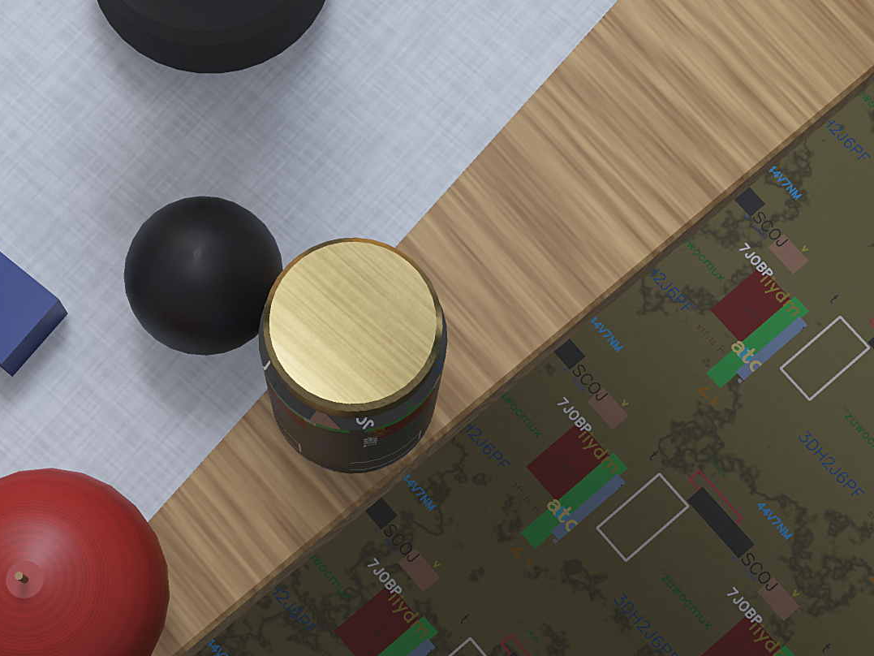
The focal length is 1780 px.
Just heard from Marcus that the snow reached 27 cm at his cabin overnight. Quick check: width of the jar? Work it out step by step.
Depth ≈ 55.9 cm
Edge pixels: (264, 375), (446, 334)
Size in the image = √((446 - 264)² + (375 - 334)²) = 187 px
True size = depth × size in the image / focal length = 55.9 × 187 / 1780 = 5.9 cm
